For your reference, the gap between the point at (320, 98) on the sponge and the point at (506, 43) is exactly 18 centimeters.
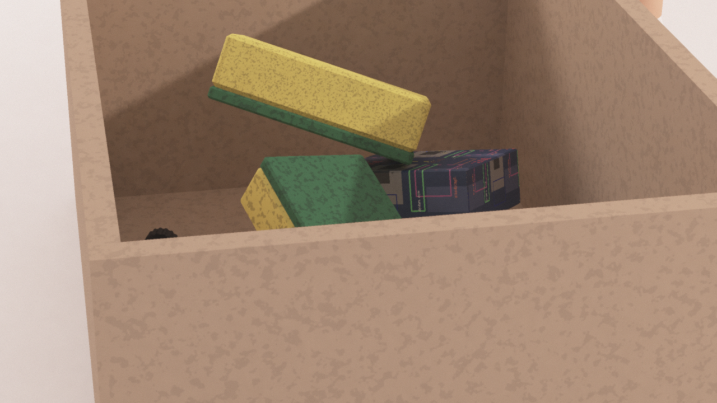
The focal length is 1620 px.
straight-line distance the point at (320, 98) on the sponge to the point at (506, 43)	18 centimeters
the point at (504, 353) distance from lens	50 centimeters
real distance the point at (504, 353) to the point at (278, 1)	32 centimeters
